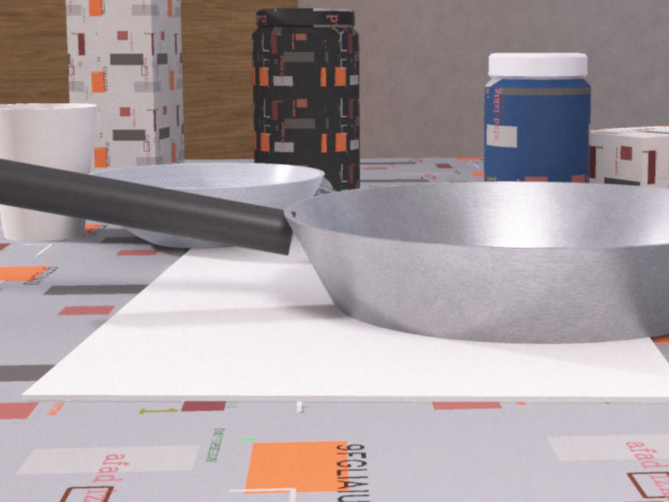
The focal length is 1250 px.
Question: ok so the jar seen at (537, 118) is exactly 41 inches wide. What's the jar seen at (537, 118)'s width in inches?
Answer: About 2.5 inches, going by the photo. Is 41 inches a typo?

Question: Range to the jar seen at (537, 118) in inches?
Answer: 29.2 inches

